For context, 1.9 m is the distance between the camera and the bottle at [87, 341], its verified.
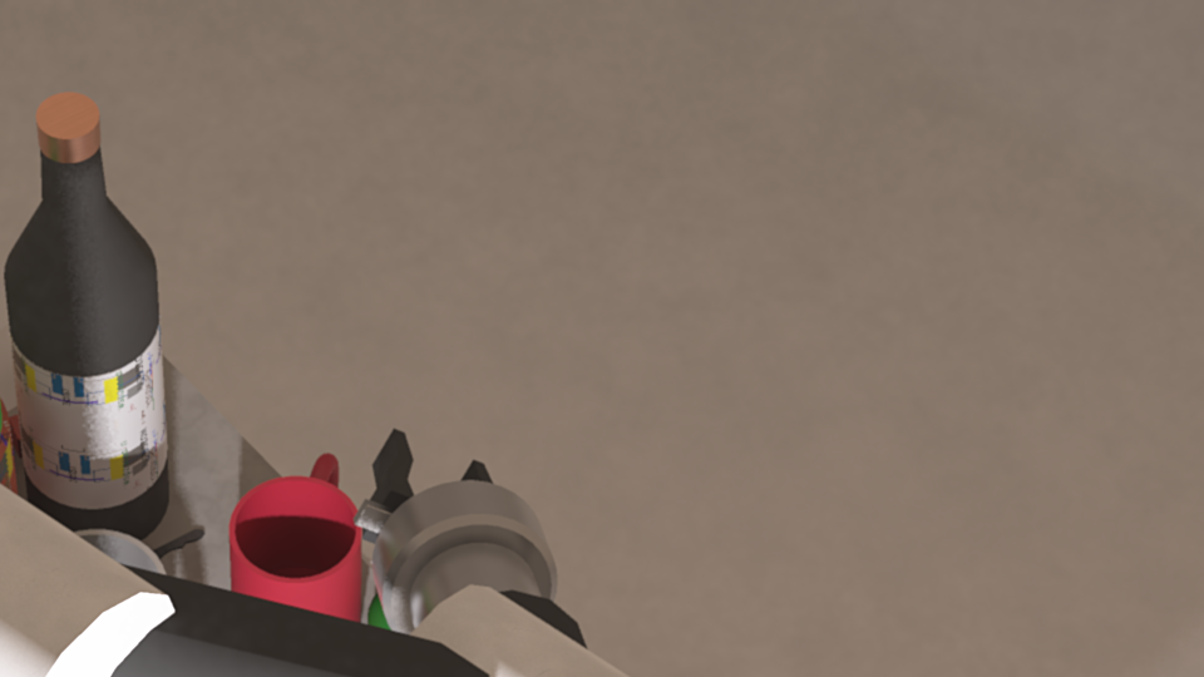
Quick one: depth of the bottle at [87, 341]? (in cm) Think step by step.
Depth: about 190.0 cm (from the question)
Answer: 190.0 cm
